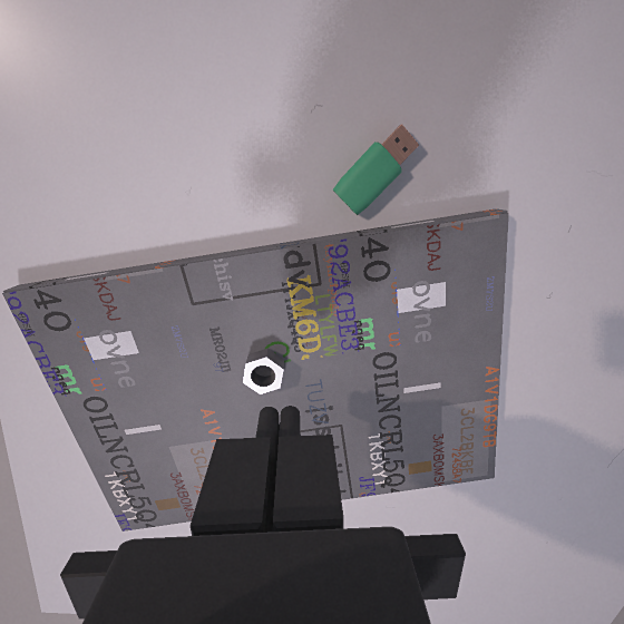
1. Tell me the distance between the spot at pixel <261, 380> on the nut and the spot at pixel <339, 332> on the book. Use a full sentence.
In the real scene, the spot at pixel <261, 380> on the nut and the spot at pixel <339, 332> on the book are separated by 4.9cm, point to point.
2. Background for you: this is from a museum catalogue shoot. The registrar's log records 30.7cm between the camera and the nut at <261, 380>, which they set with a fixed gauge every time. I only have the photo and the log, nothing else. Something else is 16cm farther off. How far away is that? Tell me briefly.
That comes to 46.7cm.
